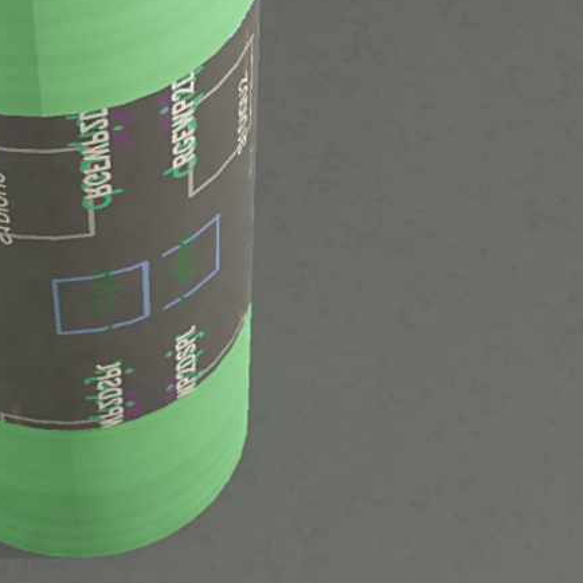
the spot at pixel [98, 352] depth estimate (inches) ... 13
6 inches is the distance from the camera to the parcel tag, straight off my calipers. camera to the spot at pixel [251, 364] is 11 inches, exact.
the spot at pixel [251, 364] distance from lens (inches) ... 11
